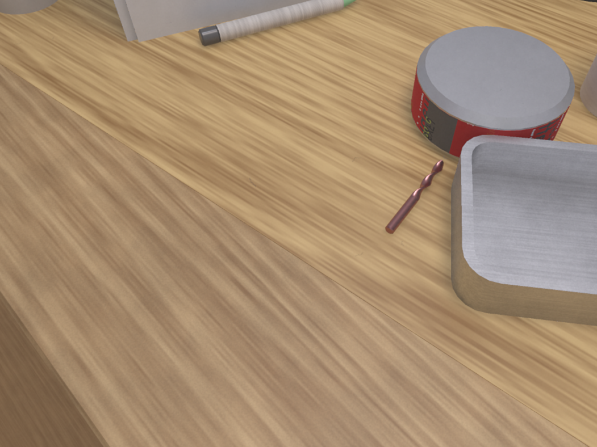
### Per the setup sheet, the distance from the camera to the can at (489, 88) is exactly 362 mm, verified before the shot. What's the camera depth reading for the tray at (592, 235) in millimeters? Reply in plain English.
Measured from the camera, the tray at (592, 235) is 338 millimetres away.

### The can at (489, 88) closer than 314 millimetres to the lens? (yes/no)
No

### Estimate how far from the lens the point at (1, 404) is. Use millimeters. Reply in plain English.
The z-distance from the camera to the point at (1, 404) is 1522 millimetres.

